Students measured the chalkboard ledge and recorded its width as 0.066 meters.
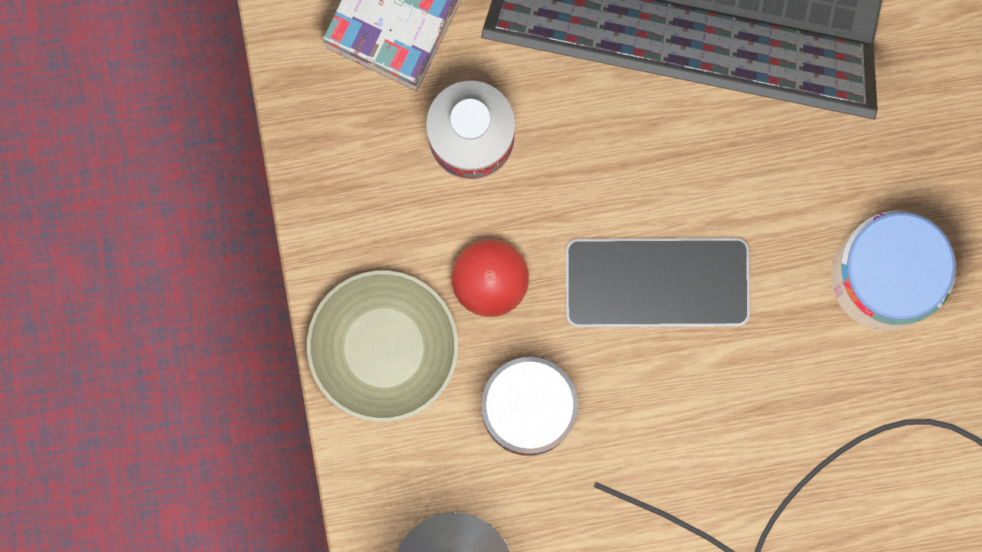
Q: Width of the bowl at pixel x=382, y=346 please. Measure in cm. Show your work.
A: Depth ≈ 281.2 cm
Endpoints: (307, 346), (457, 346)
Apparent span = 457 - 307 = 150 px
Focal length ≈ 3570 px
Physical span = depth · apparent span / focal length = 281.2 · 150 / 3570 = 11.8 cm
